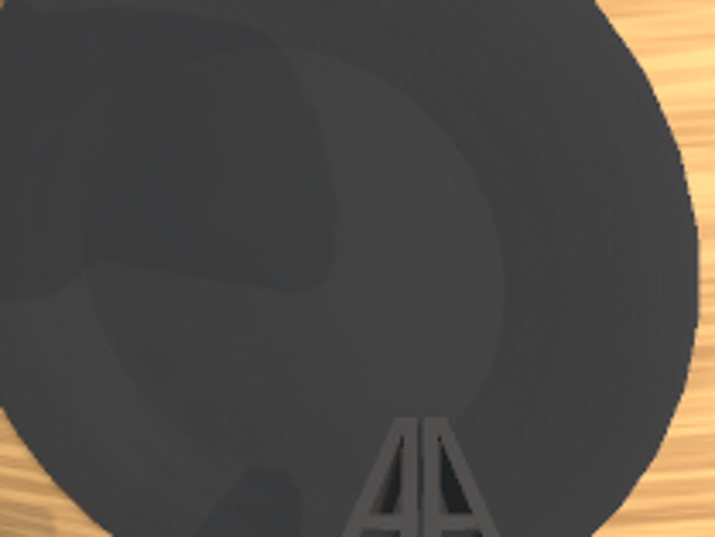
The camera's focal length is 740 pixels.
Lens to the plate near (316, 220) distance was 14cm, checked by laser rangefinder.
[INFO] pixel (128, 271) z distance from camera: 16cm.
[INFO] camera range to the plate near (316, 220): 14cm.
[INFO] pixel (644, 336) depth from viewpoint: 12cm.
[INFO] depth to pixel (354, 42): 13cm.
